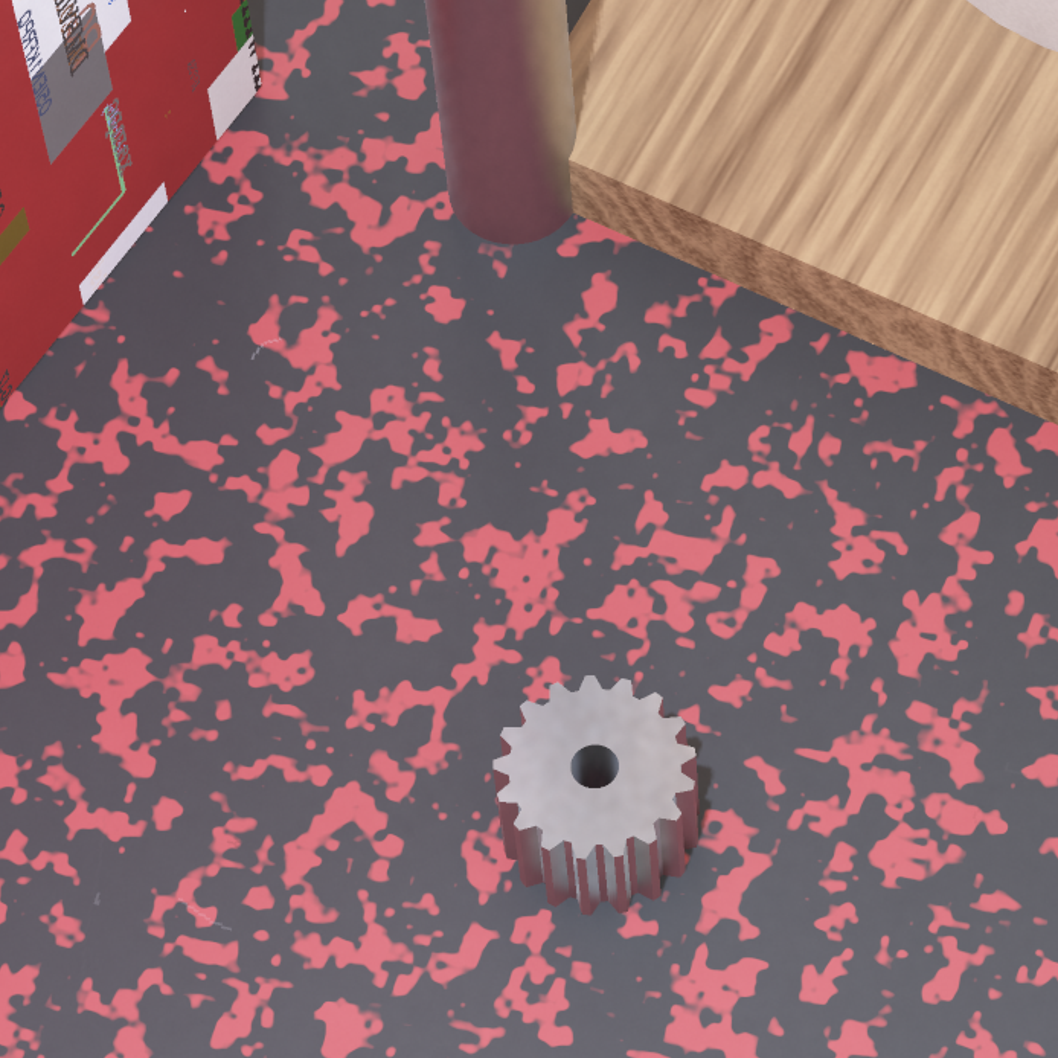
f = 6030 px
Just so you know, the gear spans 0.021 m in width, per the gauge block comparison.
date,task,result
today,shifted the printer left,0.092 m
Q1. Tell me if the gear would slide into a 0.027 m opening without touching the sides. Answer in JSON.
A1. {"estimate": true}

